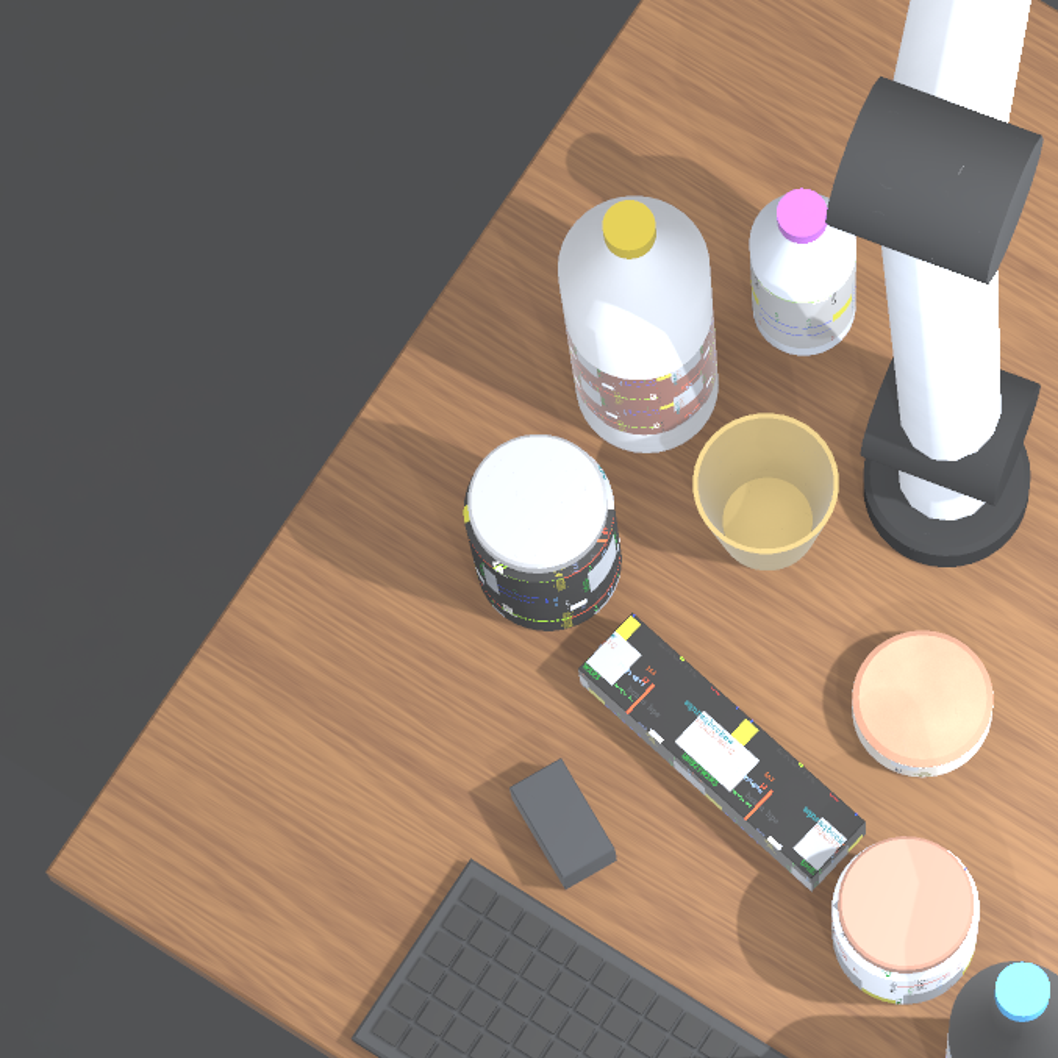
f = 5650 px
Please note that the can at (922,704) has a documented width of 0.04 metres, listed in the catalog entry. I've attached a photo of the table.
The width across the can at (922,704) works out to 0.04 metres.
